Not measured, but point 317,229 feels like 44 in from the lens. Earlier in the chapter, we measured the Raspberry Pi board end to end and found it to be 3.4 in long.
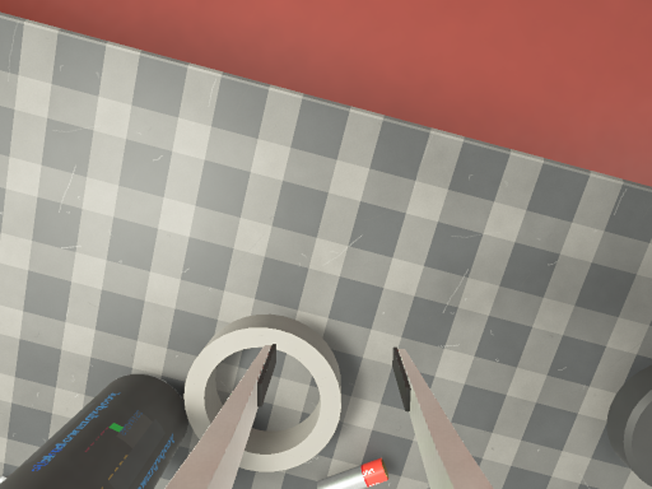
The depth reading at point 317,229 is 10.3 in.
